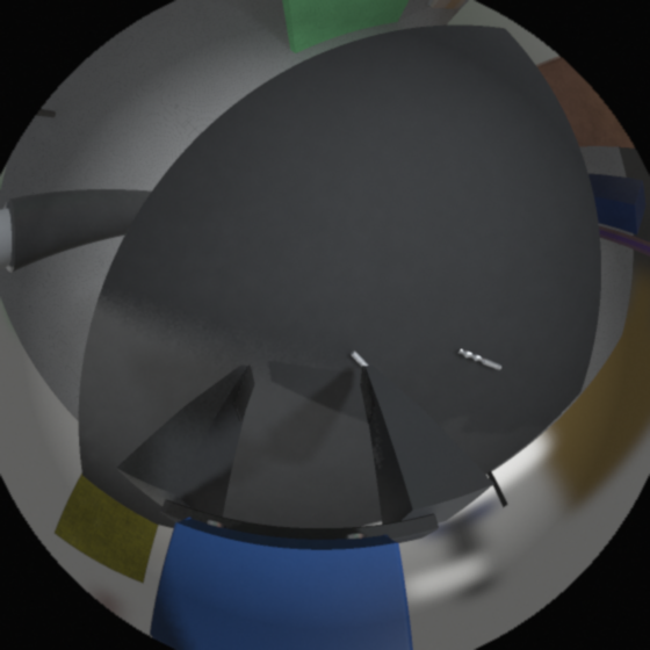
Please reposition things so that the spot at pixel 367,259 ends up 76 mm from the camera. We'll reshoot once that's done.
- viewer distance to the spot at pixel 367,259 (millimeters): 104
